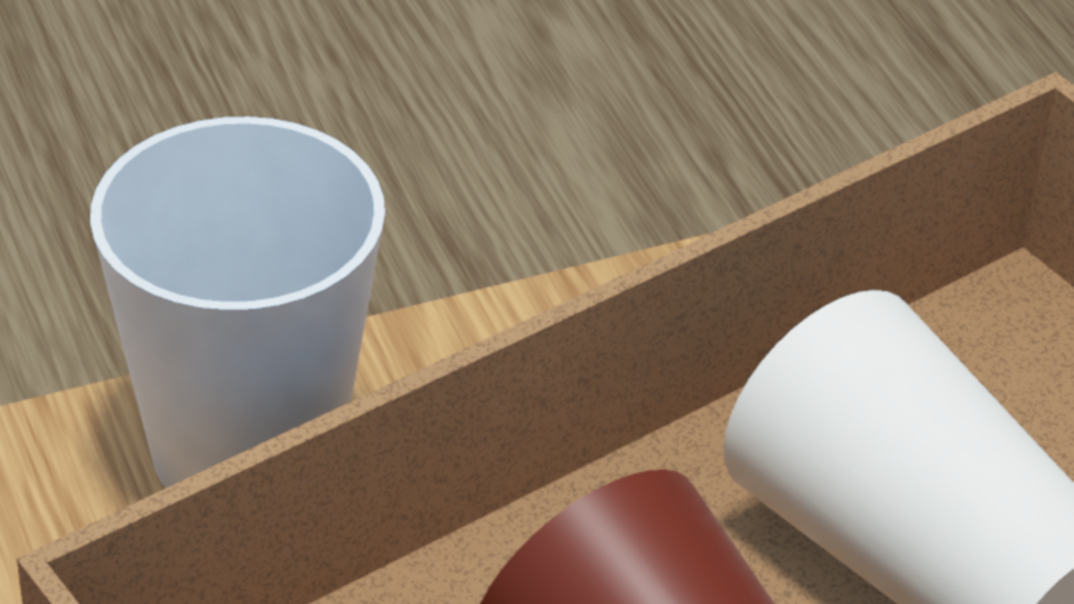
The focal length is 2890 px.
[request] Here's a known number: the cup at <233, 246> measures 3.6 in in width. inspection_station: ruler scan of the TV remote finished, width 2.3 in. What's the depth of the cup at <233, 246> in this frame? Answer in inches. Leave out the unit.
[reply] 41.4
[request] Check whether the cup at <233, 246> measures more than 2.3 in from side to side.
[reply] Yes
